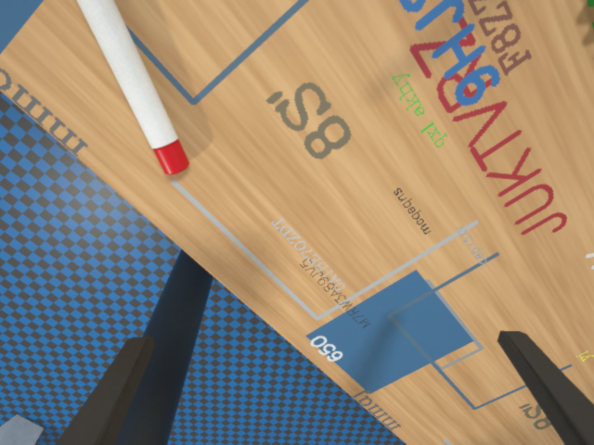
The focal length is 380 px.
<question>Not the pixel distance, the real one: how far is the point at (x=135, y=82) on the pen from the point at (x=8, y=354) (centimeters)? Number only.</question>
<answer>137.8</answer>
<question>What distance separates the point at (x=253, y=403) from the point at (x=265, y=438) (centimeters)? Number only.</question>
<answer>20.3</answer>
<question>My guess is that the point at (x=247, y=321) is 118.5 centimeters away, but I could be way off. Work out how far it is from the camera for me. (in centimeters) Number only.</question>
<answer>110</answer>
